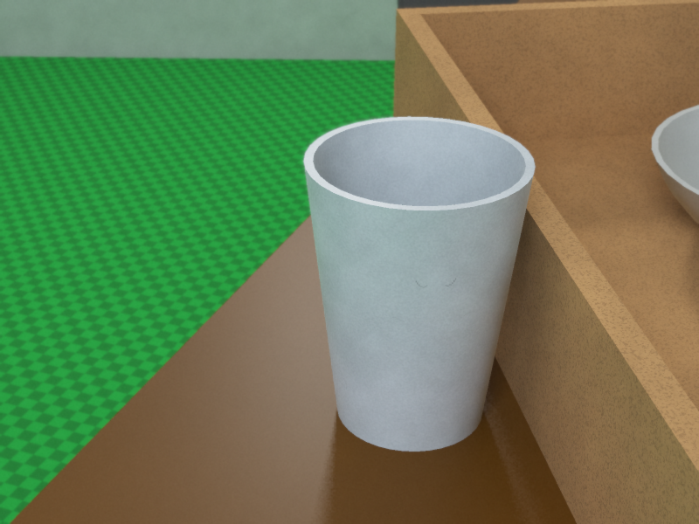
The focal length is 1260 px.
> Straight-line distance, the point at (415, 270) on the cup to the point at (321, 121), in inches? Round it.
88 in
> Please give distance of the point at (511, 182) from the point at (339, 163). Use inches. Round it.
2 in
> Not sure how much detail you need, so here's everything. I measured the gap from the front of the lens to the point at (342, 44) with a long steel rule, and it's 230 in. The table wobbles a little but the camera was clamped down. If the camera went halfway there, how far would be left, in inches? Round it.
115 in
